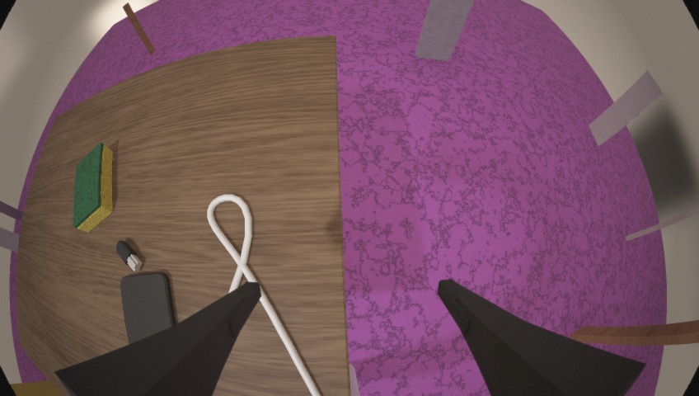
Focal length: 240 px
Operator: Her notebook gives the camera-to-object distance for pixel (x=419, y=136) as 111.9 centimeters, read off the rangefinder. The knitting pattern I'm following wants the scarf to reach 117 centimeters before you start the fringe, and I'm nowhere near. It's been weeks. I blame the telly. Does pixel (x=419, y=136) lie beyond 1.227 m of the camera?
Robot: No.
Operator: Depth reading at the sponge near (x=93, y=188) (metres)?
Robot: 0.144 m.
